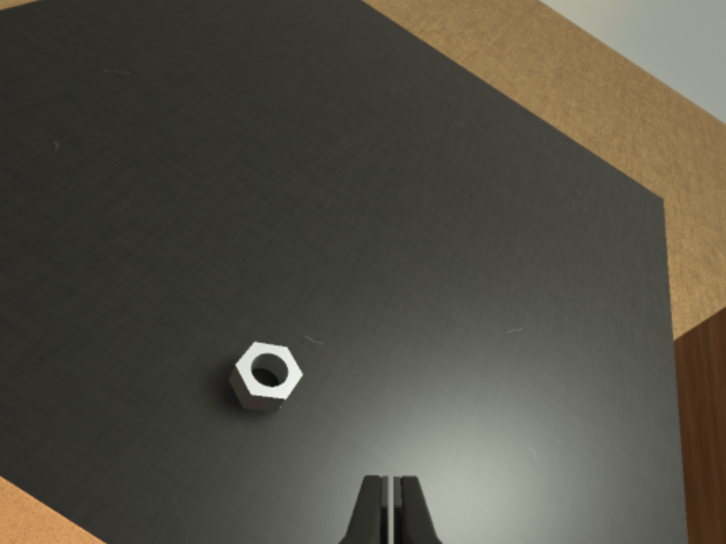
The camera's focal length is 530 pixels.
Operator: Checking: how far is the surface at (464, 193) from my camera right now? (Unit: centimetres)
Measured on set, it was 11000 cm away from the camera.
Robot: It looks closer to 51.4 cm, so I'd double-check that 11000 cm.
